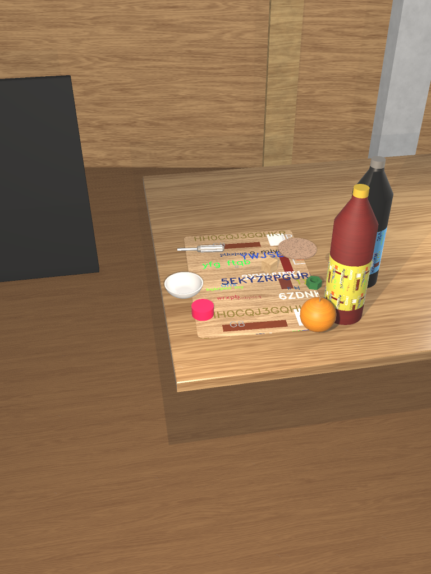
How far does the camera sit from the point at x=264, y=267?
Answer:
approximately 144.3cm
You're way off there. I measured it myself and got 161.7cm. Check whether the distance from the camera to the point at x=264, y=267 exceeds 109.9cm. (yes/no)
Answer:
yes
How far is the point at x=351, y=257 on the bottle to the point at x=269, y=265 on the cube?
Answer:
approximately 32.1cm
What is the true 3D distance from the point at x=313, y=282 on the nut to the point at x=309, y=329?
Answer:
approximately 19.4cm
